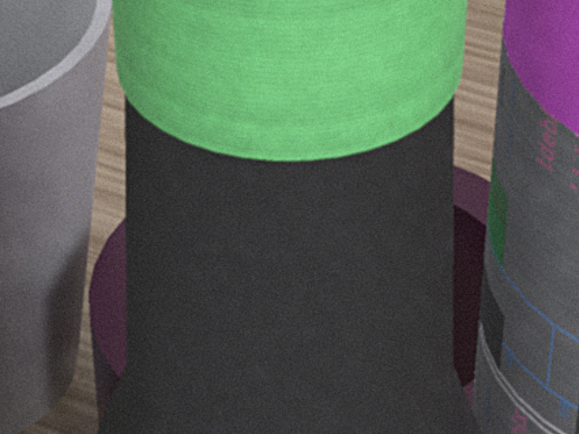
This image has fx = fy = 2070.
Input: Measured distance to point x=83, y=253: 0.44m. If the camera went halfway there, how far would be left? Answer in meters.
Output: 0.22
